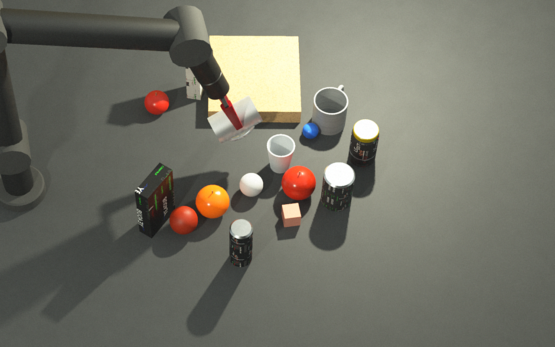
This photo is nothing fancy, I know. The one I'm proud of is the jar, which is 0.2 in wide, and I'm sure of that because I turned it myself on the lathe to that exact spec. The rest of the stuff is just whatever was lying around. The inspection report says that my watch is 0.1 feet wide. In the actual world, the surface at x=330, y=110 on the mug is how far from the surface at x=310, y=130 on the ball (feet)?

0.4 feet

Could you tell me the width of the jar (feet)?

I think there's been a mix-up: it looks like 0.2 feet, not 0.2 in.

